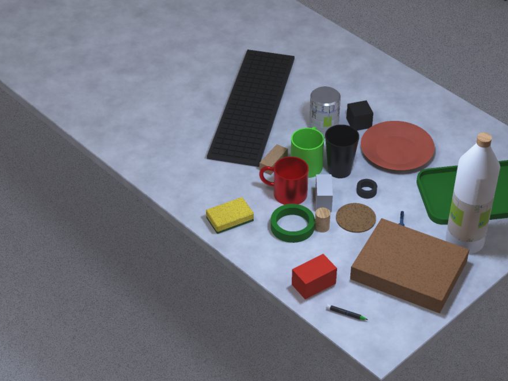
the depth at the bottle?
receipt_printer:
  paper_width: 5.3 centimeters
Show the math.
Physical span ≈ 8.7 cm
Endpoints: (453, 188), (493, 196)
Span in the image = √((493 - 453)² + (196 - 188)²) = 41 px
Focal length ≈ 1130 px
Distance = focal length · physical span / span in the image = 1130 · 8.7 / 41 = 239.8 cm
